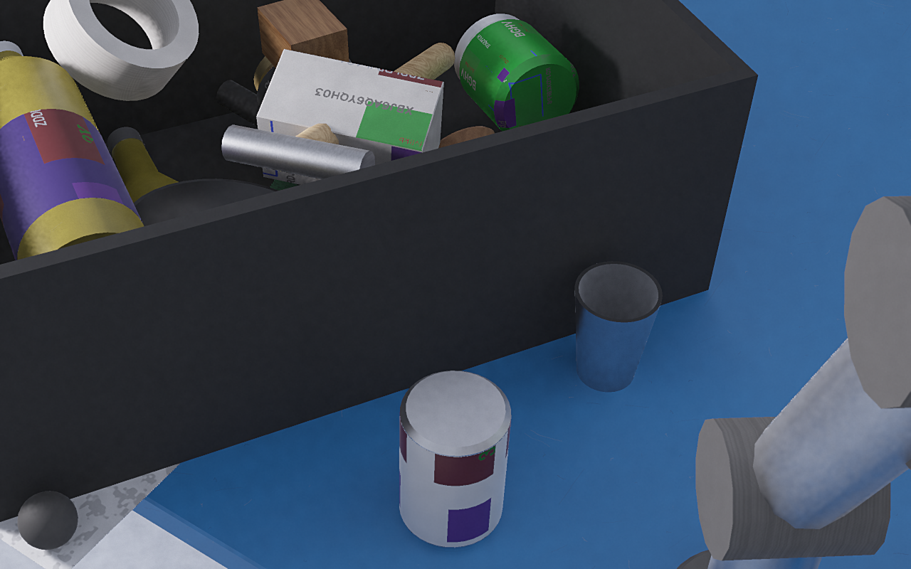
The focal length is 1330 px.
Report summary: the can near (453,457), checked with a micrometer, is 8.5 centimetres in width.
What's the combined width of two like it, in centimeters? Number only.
17
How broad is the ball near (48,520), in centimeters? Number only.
4.6
